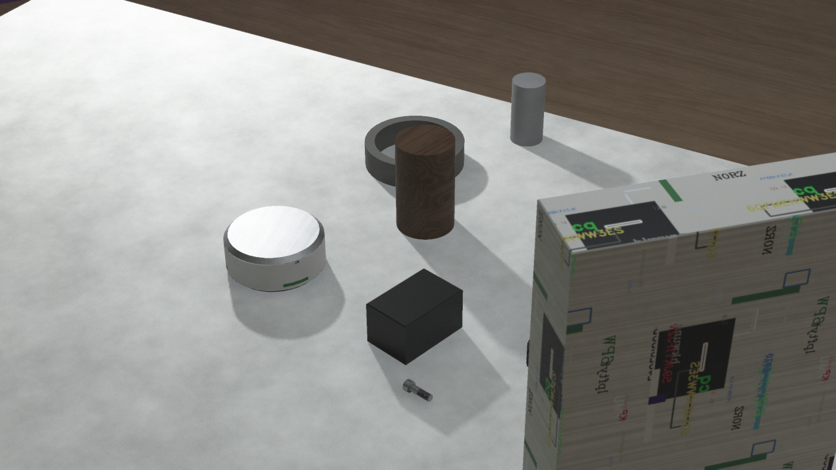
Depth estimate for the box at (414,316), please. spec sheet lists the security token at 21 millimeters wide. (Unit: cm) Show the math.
Actual size ≈ 5.5 cm
Edge pixels: (395, 286), (434, 344)
Apparent size = √((434 − 395)² + (344 − 286)²) = 70 px
Focal length ≈ 1320 px
Distance = focal length × actual size ÷ apparent size = 1320 × 5.5 ÷ 70 = 103.7 cm
